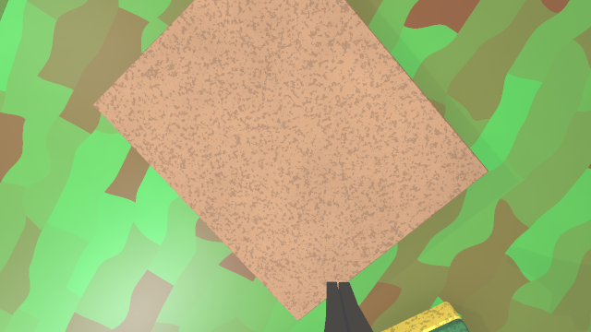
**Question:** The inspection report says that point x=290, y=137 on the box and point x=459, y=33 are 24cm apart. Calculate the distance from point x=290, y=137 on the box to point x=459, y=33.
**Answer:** 24cm

